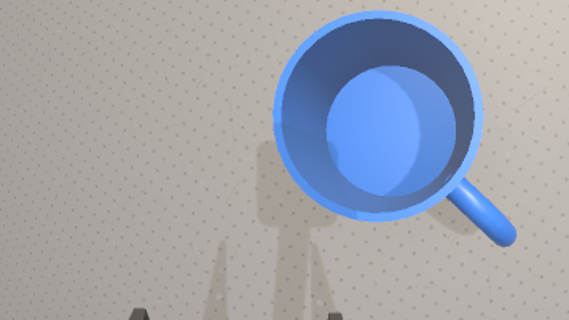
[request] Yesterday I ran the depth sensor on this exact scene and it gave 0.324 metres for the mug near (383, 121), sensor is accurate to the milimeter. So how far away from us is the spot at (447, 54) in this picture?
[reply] It's 0.219 metres away.
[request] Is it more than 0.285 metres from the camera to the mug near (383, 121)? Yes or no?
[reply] yes
